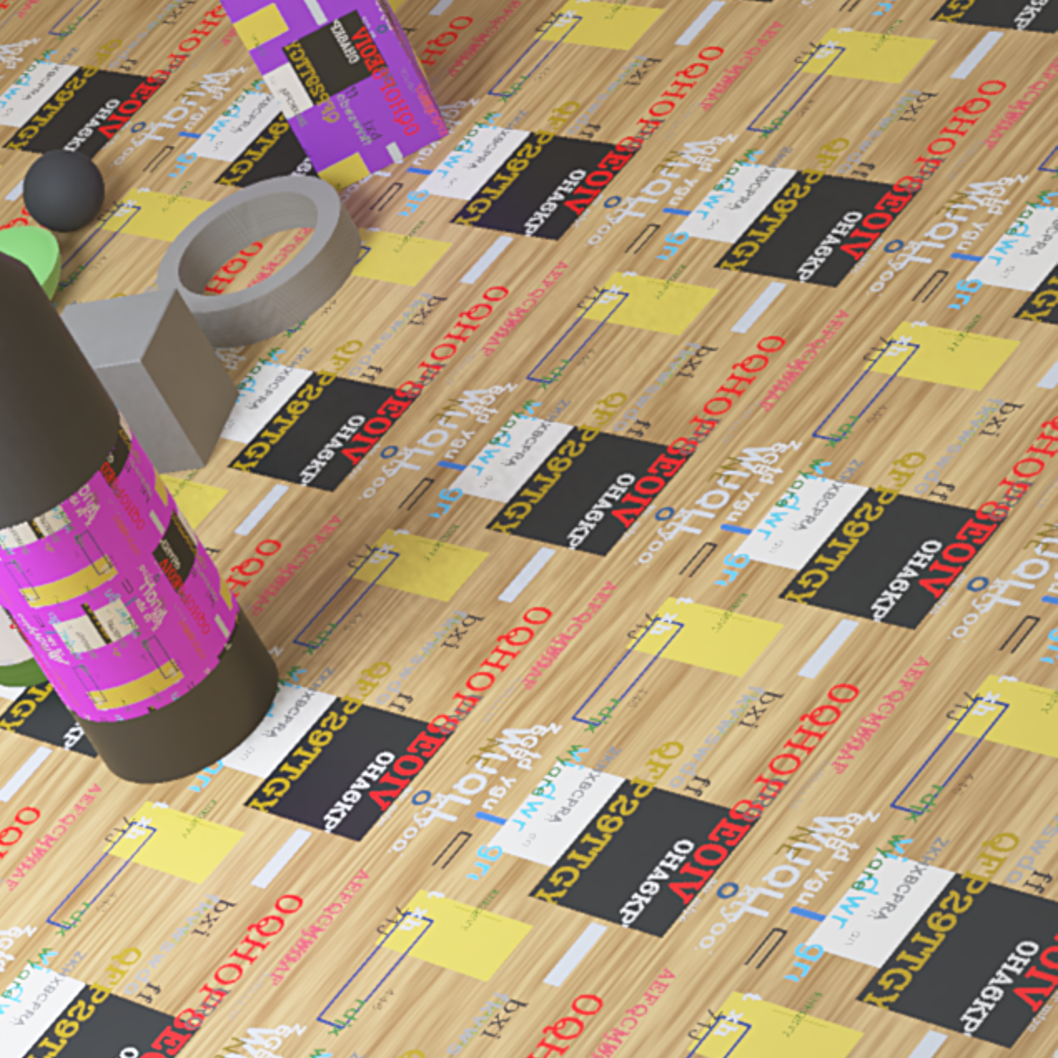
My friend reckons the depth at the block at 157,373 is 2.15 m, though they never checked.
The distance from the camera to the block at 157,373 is 2.24 m.
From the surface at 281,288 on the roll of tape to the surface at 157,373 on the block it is 0.1 m.
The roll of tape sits 2.31 m from the camera.
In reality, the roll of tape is 0.09 m wide.
